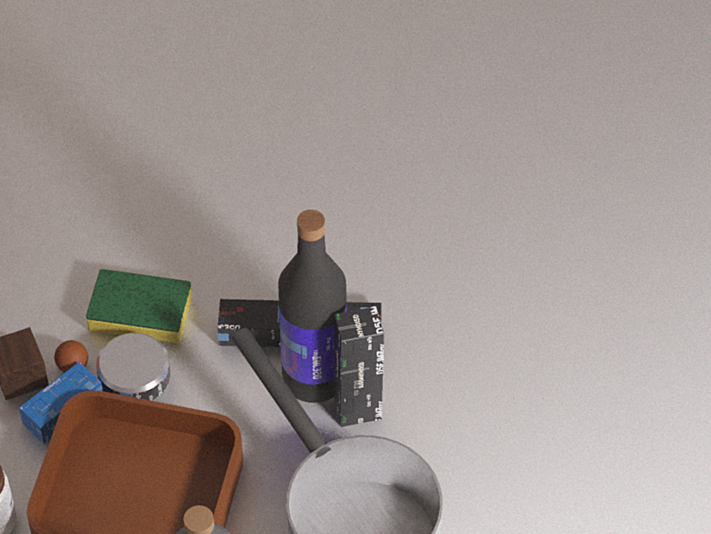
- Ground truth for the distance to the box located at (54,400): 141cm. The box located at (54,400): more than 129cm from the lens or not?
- Yes.
